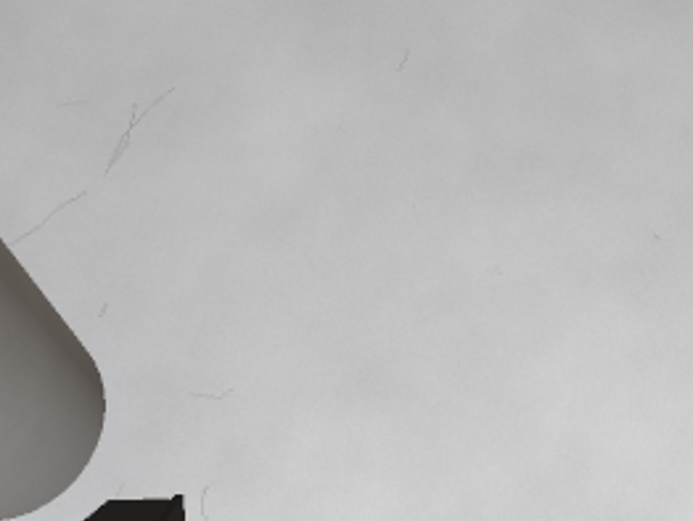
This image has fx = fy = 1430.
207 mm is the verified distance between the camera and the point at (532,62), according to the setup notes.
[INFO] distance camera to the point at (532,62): 207 mm
